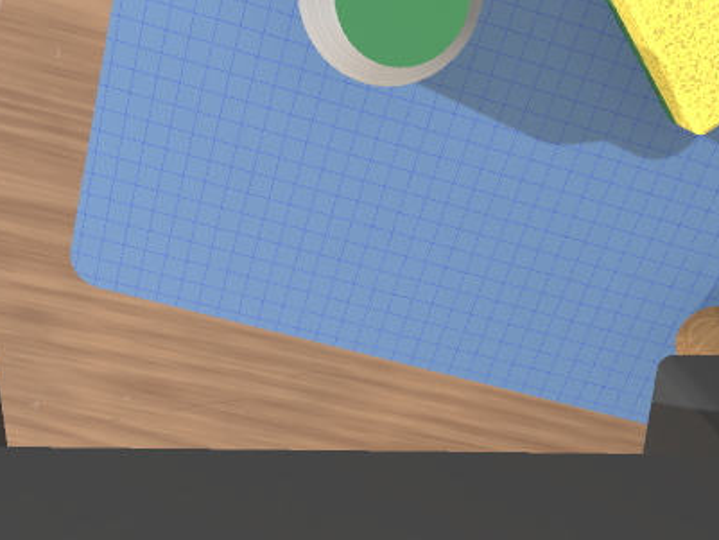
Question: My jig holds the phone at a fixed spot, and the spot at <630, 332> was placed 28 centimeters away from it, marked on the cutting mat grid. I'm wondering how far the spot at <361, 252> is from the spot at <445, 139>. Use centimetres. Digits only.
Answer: 4.4

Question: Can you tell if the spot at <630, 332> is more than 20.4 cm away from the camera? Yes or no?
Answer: yes

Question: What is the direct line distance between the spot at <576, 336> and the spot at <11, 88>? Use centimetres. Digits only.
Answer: 19.4

